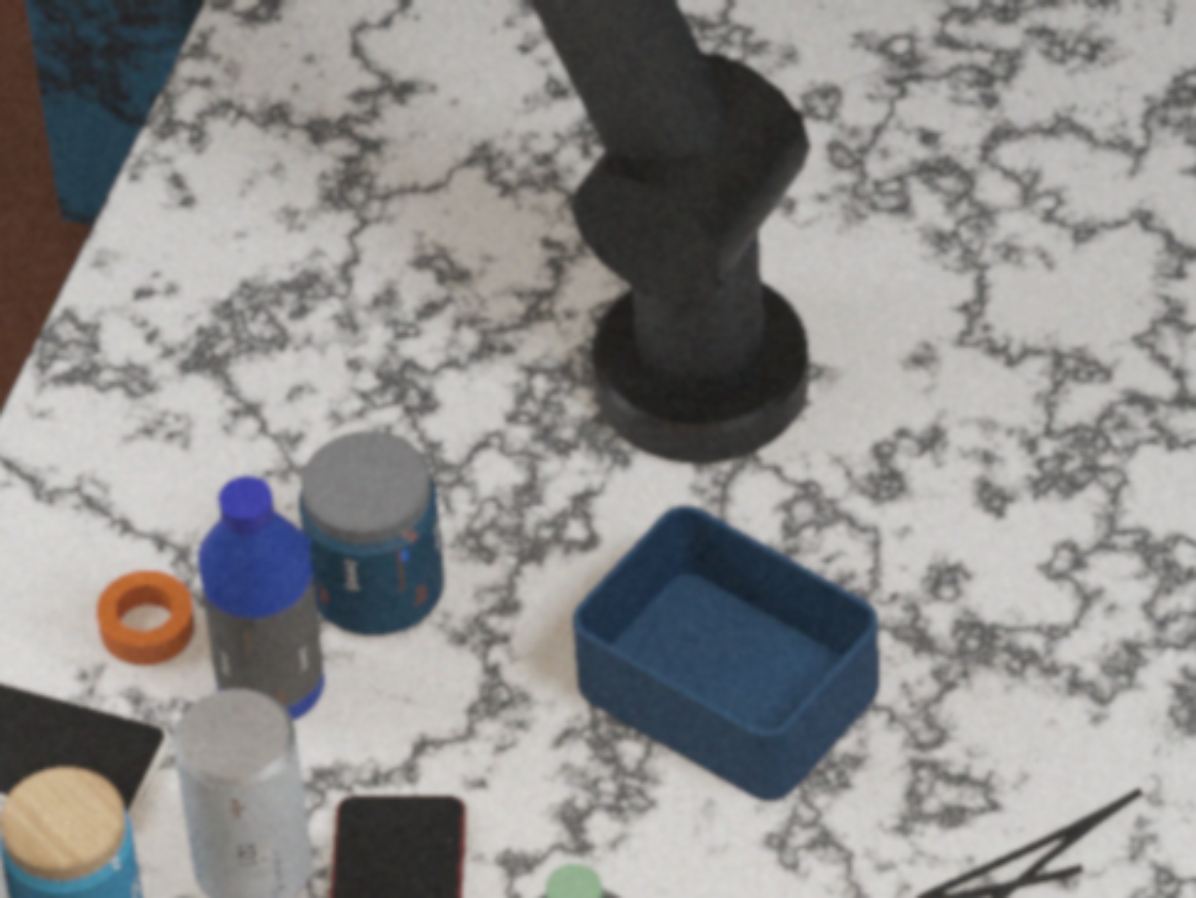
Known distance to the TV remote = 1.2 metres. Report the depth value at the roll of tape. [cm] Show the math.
Actual span ≈ 5.4 cm
Endpoints: (97, 617), (193, 617)
Span in pixels = 193 - 97 = 96 px
Focal length ≈ 6960 px
Distance from the camera = focal length × actual span / span in pixels = 6960 × 5.4 / 96 = 391.5 cm
